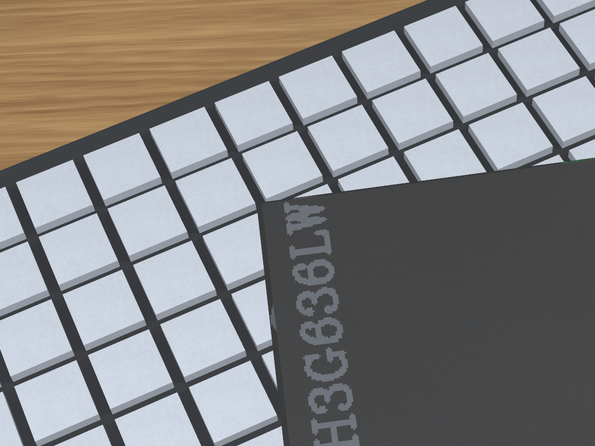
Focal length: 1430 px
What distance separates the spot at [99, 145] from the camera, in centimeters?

approx. 38.4 cm

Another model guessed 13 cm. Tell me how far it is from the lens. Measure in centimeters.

approx. 38.4 cm

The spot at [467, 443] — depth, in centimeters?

approx. 18.3 cm

